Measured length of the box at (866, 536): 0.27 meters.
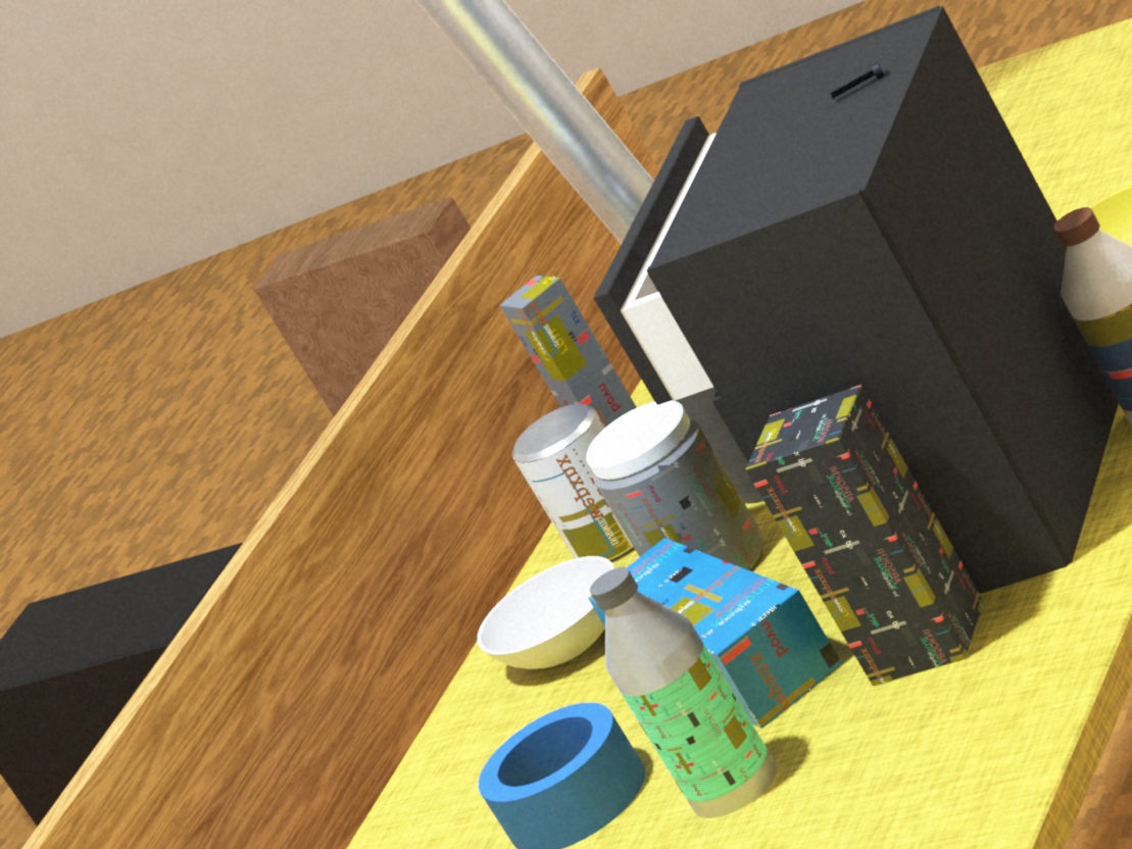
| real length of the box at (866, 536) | 0.27 meters |
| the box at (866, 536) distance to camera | 3.6 meters |
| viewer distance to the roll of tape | 3.7 meters |
